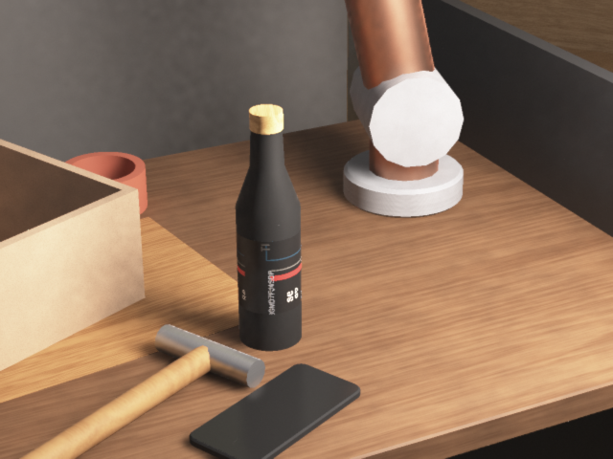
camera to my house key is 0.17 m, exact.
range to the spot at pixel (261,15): 2 m
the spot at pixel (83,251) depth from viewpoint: 1.34 m
